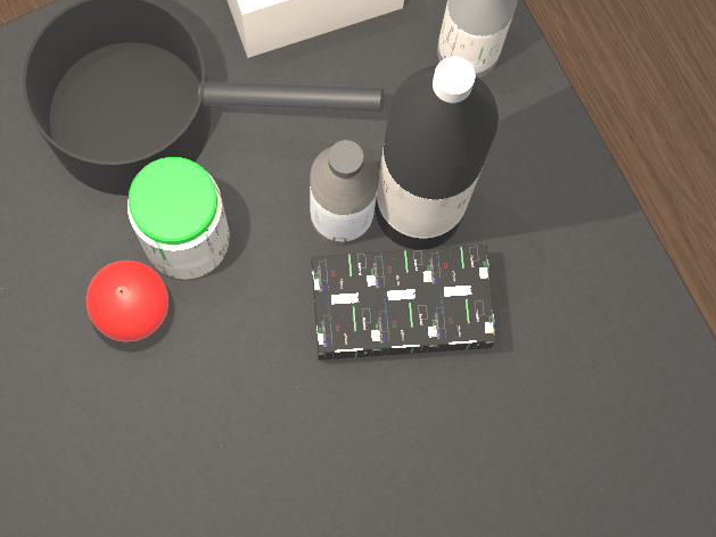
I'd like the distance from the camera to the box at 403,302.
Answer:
45.1 in.
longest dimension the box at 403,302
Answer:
6.6 in.
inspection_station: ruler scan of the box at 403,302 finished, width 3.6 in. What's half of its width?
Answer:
1.8 in.
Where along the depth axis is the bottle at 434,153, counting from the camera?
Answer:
35 in.
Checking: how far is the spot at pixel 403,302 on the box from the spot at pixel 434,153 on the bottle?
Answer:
8.2 in.
